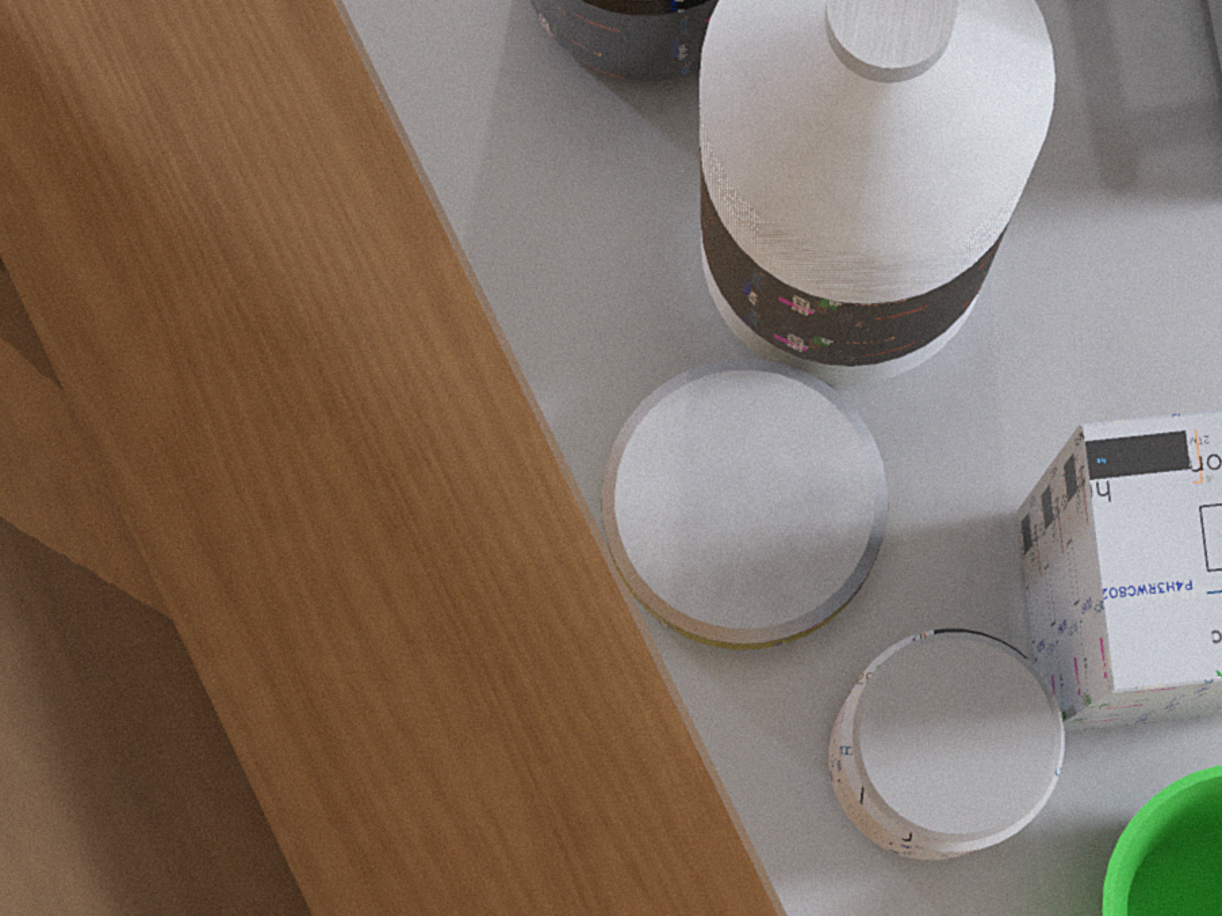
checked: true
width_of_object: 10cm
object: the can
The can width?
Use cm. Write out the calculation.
Real size = 10.0 cm, as given
There's nothing to calculate: the width is 10.0 cm.
